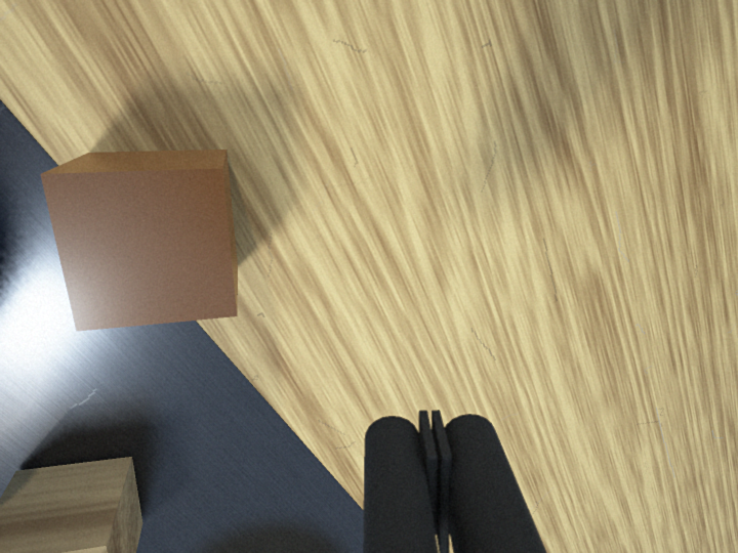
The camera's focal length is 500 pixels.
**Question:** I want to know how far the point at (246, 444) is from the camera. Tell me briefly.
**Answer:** The depth is 180 mm.

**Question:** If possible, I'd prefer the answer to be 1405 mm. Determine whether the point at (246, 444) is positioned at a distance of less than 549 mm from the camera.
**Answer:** yes

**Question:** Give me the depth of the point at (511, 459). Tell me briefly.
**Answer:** It's about 214 mm away.

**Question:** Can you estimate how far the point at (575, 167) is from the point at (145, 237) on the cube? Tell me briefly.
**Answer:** Close to 138 mm.

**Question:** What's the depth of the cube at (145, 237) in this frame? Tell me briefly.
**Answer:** Depth: 112 mm.

